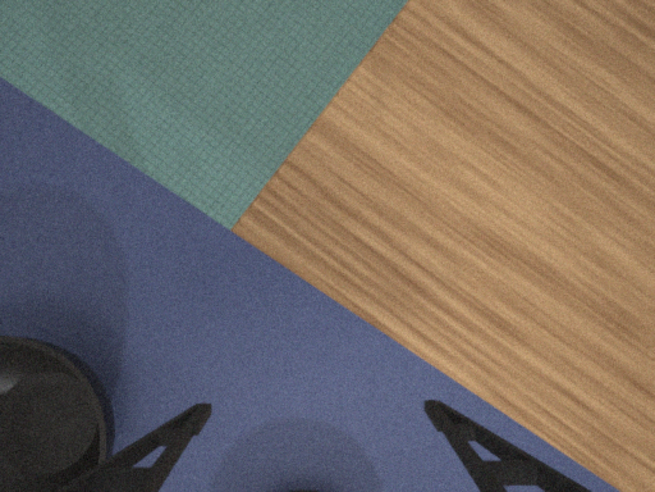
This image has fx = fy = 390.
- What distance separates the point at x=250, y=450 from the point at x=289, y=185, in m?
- 0.165 meters.
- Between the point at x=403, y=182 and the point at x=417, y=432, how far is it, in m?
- 0.157 meters.
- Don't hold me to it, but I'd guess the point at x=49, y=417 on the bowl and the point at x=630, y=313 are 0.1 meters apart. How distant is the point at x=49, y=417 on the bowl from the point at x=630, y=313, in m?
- 0.365 meters.
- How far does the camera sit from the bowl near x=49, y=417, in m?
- 0.226 meters.
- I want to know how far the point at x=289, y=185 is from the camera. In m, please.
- 0.25 meters.
